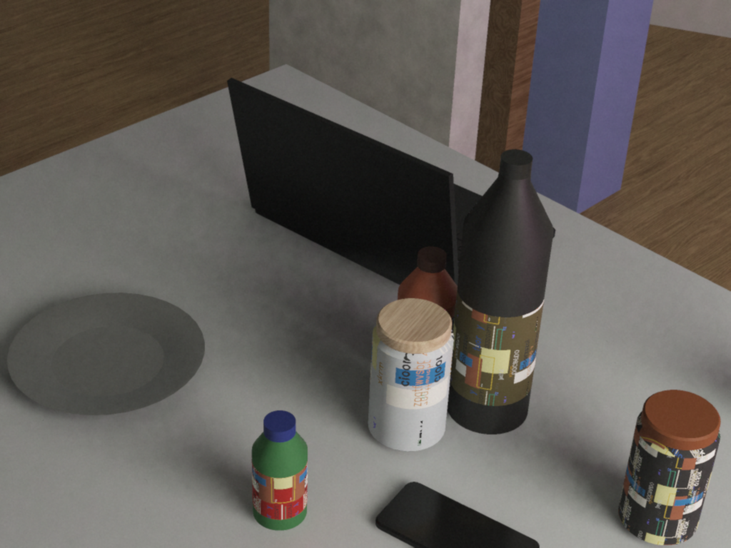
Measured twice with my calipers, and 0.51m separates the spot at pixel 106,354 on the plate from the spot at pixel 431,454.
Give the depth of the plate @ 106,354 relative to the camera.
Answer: approx. 1.93m
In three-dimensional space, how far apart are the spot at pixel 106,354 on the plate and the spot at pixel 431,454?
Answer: 0.51m
